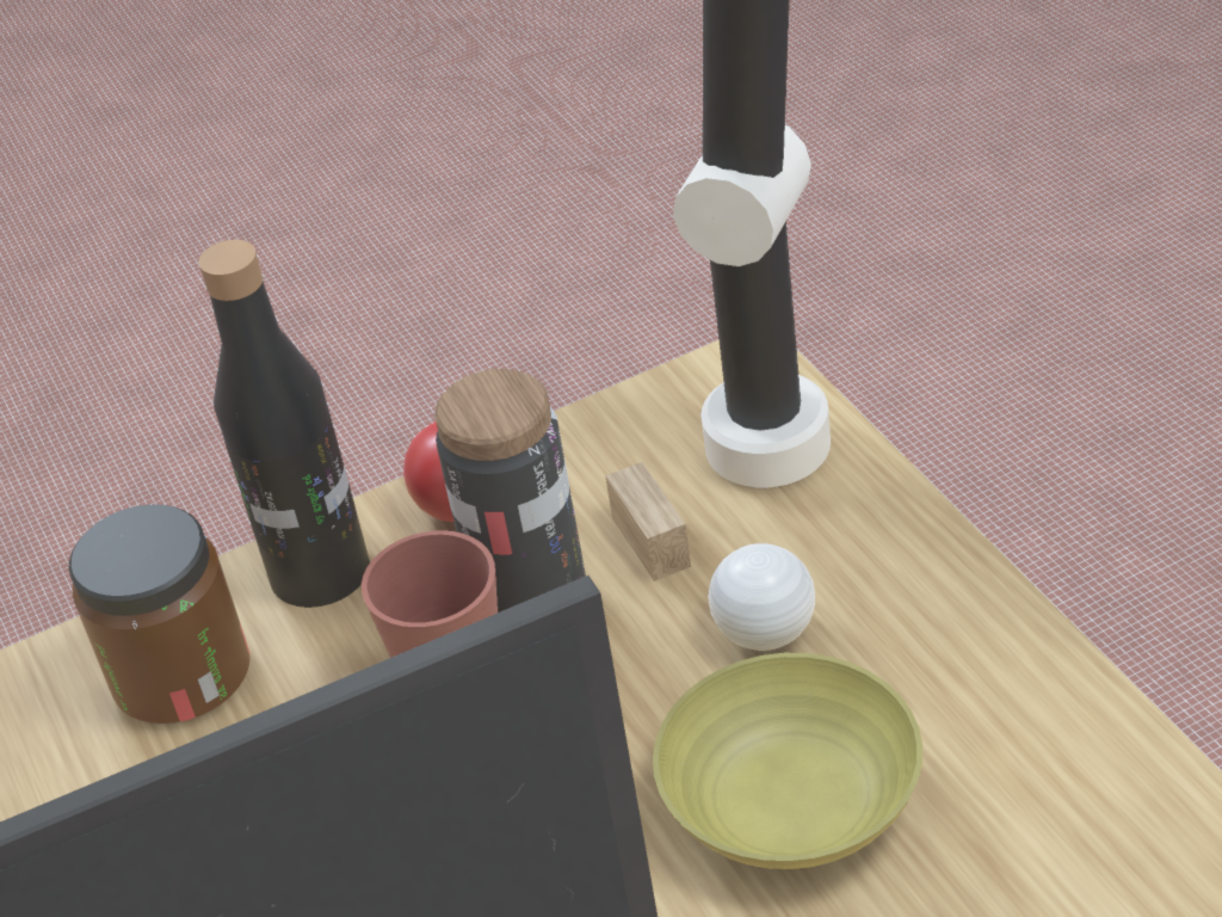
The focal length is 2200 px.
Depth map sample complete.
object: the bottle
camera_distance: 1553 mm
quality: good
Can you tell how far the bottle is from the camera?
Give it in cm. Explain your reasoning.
Depth ~ 155.3 cm (from the question)
No estimate is needed, so the answer is 155.3 cm.
